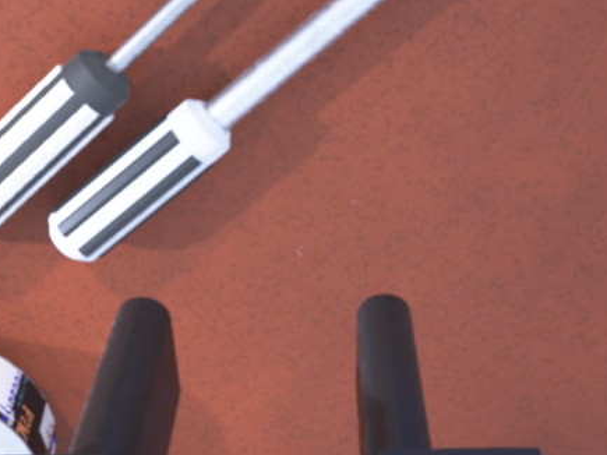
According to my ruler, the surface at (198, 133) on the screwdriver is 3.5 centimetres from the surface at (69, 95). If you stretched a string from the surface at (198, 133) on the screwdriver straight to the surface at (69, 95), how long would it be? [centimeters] 3.5 centimetres
